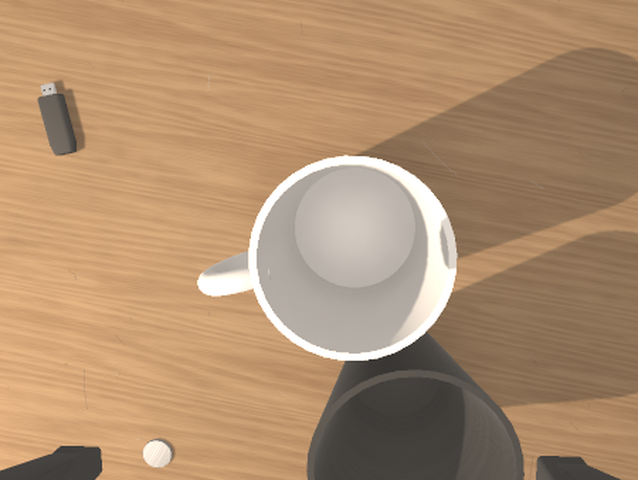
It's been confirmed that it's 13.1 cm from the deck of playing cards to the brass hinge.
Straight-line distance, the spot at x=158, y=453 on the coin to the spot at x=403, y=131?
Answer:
~26.1 cm
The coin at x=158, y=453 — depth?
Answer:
~29.6 cm
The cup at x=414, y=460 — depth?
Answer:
~23.8 cm
